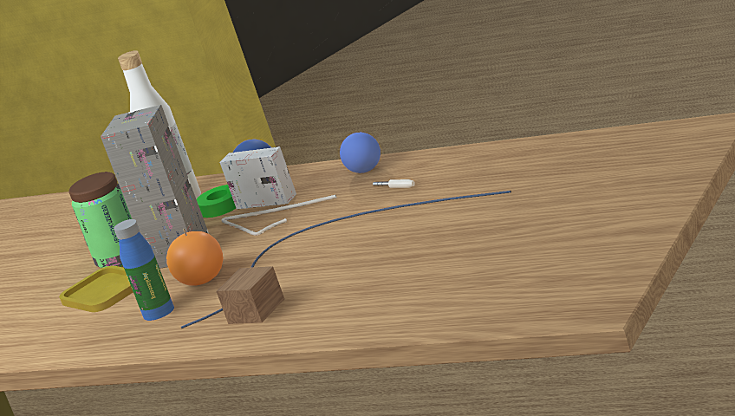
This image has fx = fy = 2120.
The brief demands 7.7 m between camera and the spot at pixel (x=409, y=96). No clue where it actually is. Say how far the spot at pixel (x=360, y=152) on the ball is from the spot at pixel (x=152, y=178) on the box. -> 0.3 m.
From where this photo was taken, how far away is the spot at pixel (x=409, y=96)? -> 5.82 m.
